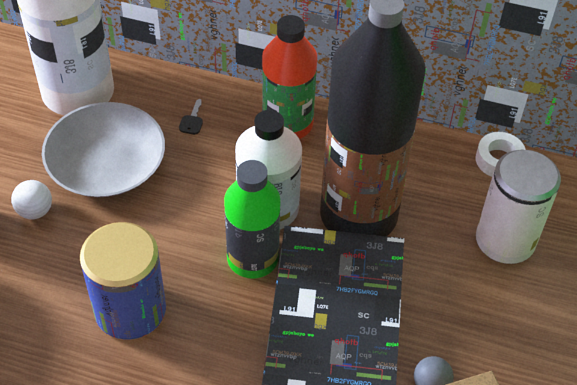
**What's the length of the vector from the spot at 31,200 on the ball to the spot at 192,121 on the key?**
approximately 8.7 in

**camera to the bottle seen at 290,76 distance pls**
approximately 43.4 in

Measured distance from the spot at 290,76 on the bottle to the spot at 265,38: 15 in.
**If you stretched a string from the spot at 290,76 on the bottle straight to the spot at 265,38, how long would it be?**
15 in

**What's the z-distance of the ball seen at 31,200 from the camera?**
approximately 42.7 in

